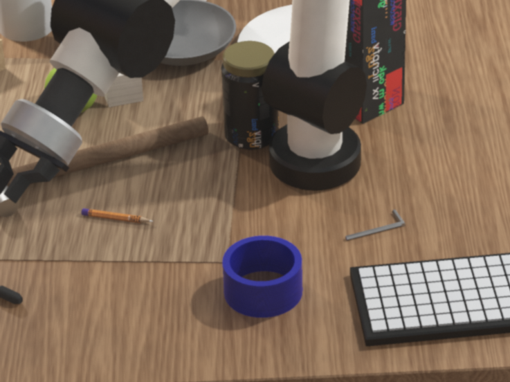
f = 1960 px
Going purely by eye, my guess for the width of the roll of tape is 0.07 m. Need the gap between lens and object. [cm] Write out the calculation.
Physical size ≈ 9.1 cm
Edges: (223, 276), (302, 276)
Size in the image = 302 − 223 = 79 px
Depth = focal length × physical size / size in the image = 1960 × 9.1 / 79 = 225.8 cm
